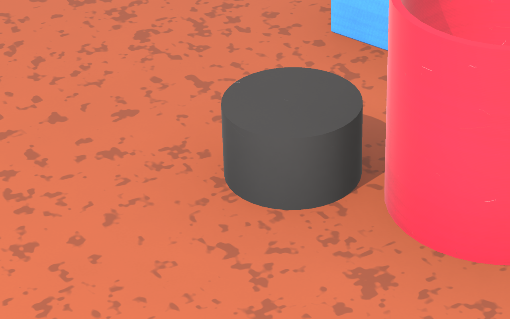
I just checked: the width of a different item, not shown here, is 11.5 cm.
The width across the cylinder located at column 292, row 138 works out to 4.9 cm.
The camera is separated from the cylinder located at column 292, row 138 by 51.7 cm.
